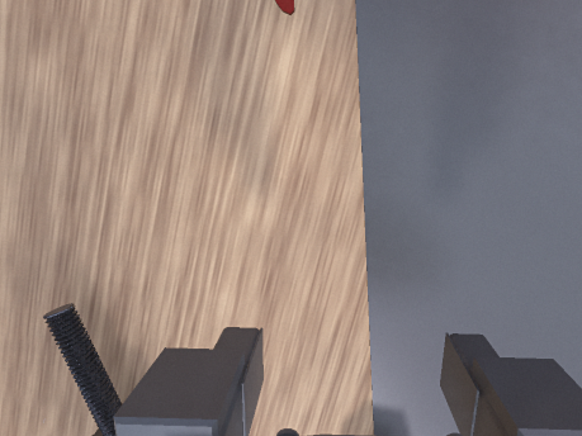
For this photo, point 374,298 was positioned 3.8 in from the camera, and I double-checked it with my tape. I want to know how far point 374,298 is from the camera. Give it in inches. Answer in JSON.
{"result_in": 3.8}
